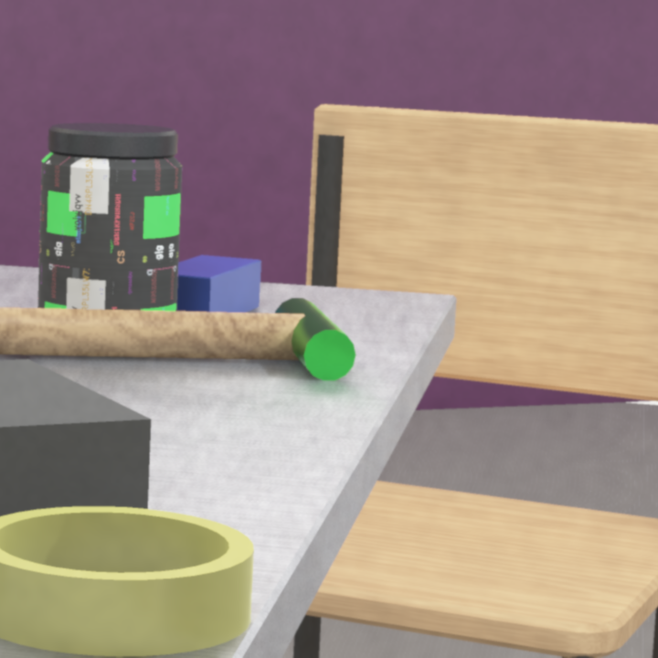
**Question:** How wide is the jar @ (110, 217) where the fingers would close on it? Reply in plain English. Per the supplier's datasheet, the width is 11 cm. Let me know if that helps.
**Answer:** According to the information above, 11 cm.

